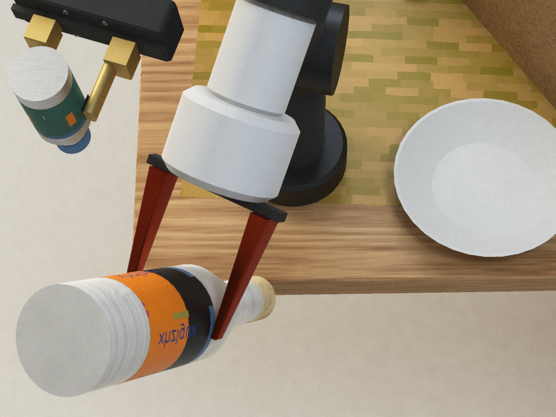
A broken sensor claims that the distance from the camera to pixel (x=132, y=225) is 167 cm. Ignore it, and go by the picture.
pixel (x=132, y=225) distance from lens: 227.1 cm
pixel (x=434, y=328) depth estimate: 217.1 cm
